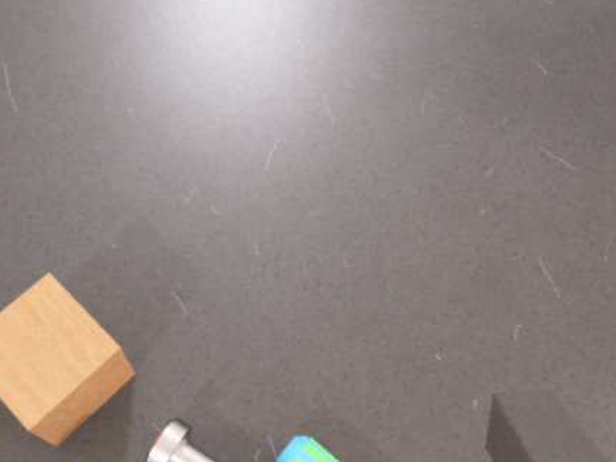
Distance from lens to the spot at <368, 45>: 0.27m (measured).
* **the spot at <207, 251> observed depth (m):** 0.225
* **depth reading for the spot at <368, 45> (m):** 0.27
